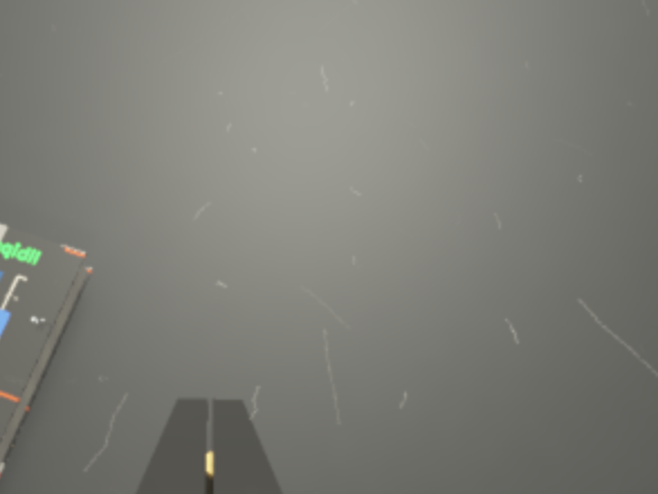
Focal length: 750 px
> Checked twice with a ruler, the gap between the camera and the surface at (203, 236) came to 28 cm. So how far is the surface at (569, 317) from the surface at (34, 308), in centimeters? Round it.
19 cm
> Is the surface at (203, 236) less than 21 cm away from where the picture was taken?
nope
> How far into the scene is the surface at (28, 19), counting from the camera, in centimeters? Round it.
31 cm
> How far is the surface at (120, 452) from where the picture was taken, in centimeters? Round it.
25 cm
